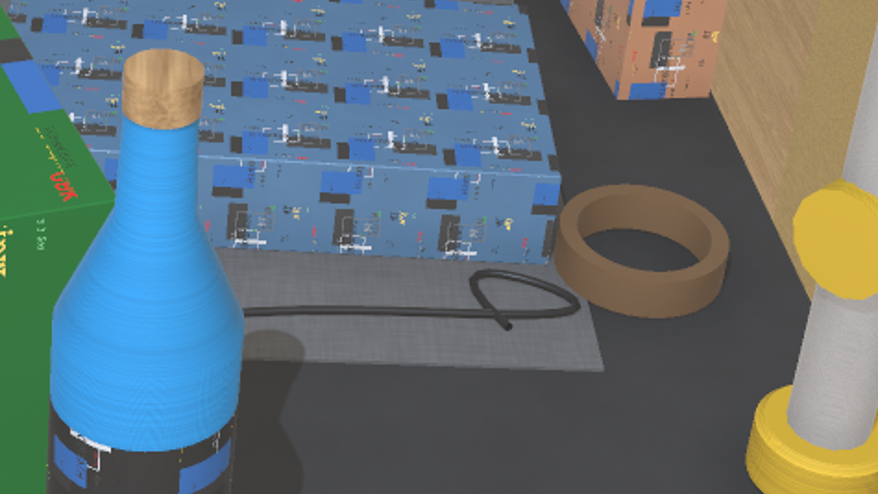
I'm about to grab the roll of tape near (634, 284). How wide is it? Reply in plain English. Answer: 9.3 centimetres
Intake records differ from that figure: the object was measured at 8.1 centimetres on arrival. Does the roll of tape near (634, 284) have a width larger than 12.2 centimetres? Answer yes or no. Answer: No.
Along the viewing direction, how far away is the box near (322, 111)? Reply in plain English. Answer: Depth: 113.9 centimetres.
